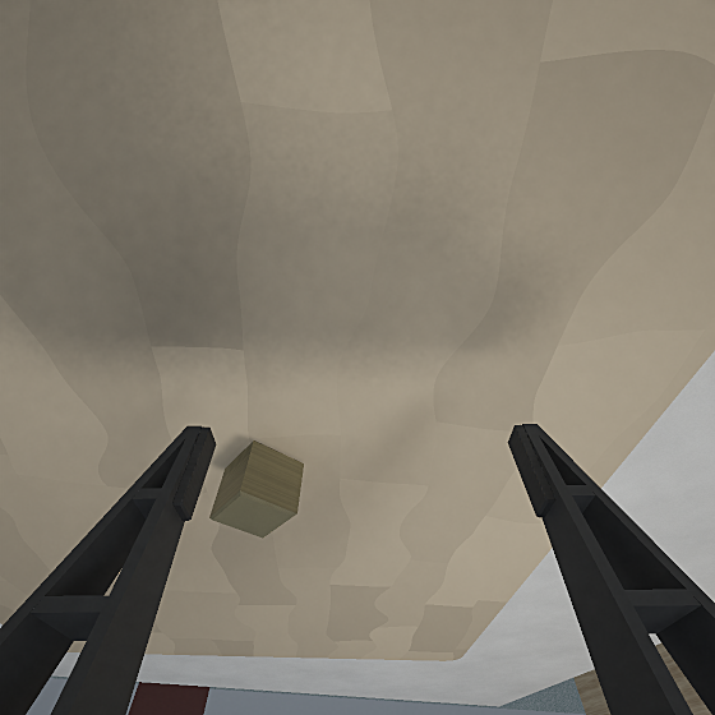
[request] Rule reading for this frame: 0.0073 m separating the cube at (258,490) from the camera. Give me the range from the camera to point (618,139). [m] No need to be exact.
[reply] 0.09 m.
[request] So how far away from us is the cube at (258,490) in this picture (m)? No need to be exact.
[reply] That 0.0073 m doesn't fit this picture. I'd estimate 0.15 m.
